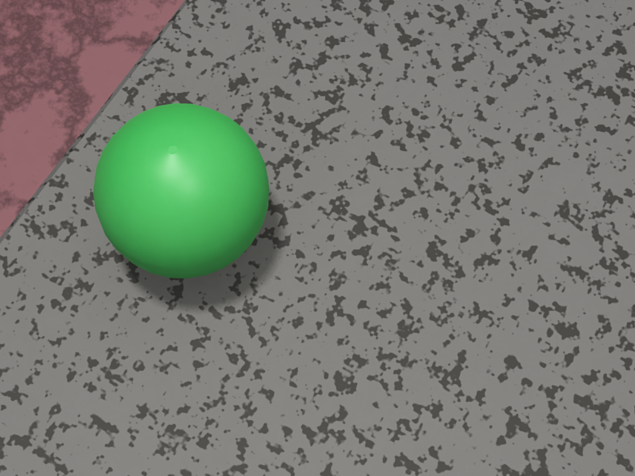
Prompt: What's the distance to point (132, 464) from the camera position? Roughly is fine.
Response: It's 26 centimetres away.

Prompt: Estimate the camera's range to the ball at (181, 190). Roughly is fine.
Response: Estimated at 25 centimetres.

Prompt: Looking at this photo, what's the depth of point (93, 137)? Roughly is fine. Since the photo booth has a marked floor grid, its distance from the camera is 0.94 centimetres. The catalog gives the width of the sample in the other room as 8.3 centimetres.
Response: 0.94 centimetres can't be right. It looks like about 30 centimetres.

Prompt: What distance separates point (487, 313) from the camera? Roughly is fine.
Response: Estimated at 28 centimetres.

